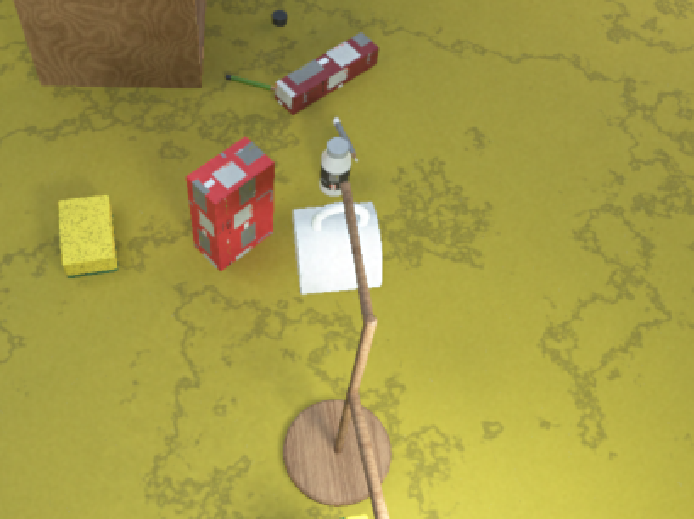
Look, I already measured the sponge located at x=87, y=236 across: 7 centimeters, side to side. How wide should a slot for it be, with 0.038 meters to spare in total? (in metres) 0.108
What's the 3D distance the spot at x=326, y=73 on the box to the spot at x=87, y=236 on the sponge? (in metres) 0.458
